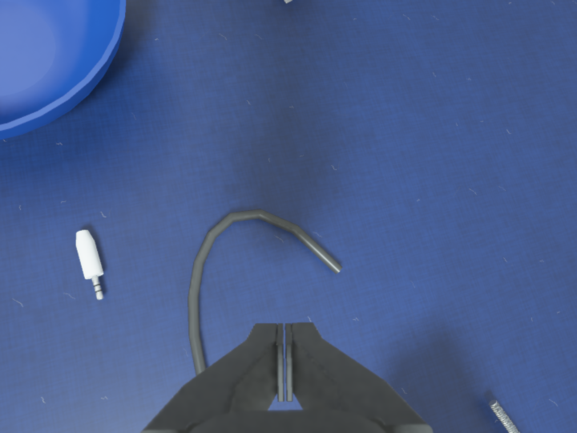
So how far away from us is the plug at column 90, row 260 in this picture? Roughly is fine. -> around 9 inches
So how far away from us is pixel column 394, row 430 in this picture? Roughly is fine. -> around 3 inches
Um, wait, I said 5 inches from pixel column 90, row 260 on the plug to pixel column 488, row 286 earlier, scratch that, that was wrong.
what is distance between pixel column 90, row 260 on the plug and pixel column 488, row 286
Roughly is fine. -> around 10 inches
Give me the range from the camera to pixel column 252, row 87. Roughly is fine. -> around 11 inches
